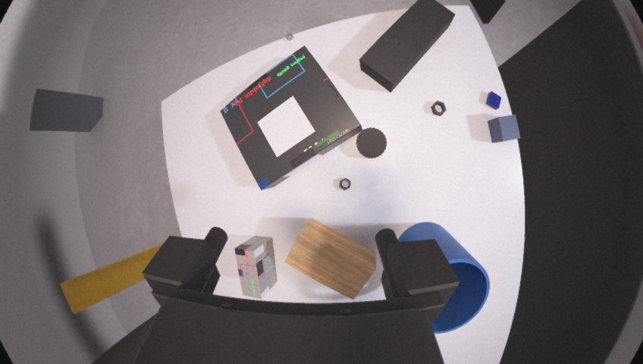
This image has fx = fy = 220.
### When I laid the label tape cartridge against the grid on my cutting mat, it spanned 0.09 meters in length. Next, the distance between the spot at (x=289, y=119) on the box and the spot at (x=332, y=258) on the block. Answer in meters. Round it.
0.16

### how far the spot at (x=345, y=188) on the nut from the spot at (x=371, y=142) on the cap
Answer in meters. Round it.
0.06

